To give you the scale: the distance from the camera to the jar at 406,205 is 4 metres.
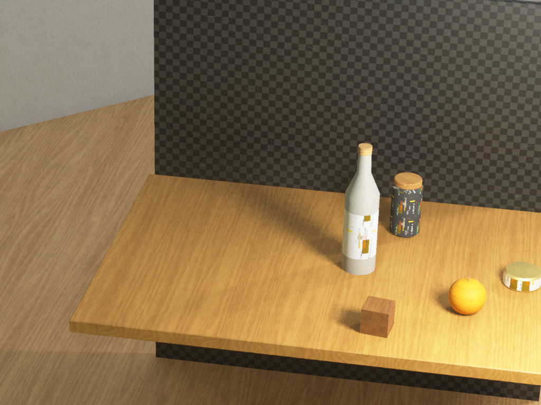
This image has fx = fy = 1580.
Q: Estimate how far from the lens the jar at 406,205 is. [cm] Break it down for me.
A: Depth = 400.0 cm (given)
So the depth is 400.0 cm.
